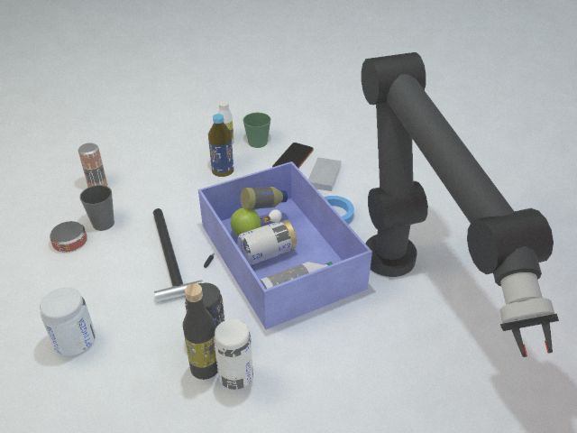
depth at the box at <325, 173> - 1.702 meters
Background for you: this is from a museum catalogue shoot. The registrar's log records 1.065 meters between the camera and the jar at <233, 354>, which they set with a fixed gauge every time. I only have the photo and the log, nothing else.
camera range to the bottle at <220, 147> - 1.588 meters
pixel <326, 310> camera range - 1.288 meters
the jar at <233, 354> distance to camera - 1.065 meters
